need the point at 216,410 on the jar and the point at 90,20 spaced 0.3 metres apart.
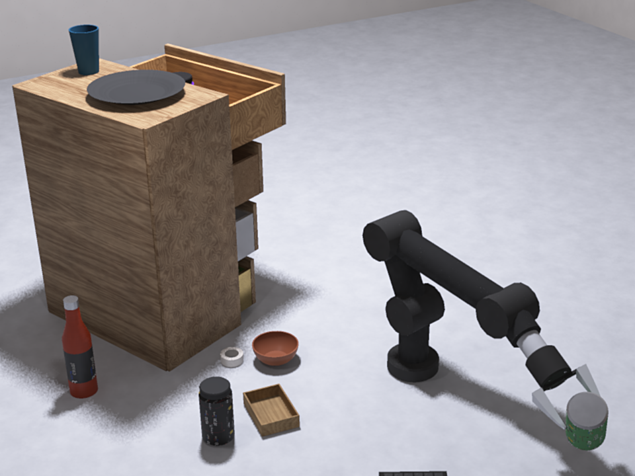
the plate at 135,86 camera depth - 2.2 metres.
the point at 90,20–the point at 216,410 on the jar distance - 2.5 metres.
